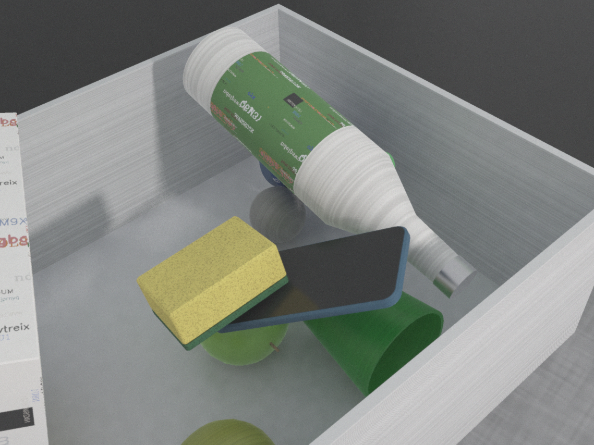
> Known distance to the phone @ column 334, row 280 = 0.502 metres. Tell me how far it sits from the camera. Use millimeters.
It's 502 millimeters.
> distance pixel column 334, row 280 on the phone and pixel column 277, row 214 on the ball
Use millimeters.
Straight line: 188 millimeters.
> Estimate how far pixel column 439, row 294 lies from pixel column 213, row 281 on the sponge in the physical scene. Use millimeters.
I get 261 millimeters.
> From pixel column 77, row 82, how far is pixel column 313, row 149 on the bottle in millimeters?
1767 millimeters
